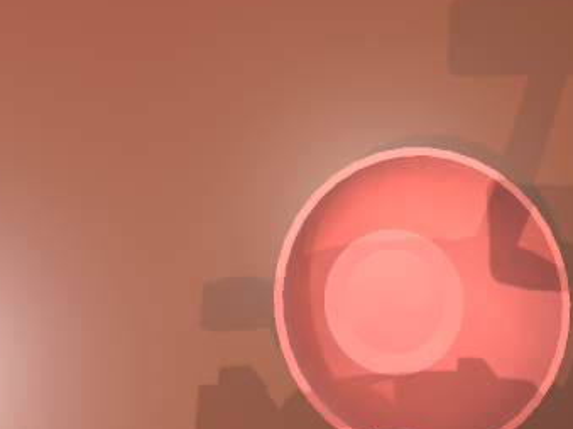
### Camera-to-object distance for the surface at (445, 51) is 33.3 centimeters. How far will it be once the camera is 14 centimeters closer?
It works out to 19.3 centimeters.

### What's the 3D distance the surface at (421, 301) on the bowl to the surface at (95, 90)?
Measured point to point, the surface at (421, 301) on the bowl and the surface at (95, 90) are 15.8 centimeters apart.

